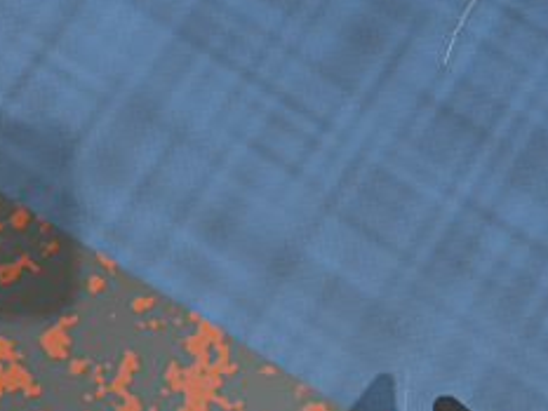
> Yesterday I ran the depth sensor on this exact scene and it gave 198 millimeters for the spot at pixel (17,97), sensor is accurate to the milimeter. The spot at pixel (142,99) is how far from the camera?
about 202 millimeters
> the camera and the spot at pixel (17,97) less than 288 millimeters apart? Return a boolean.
true
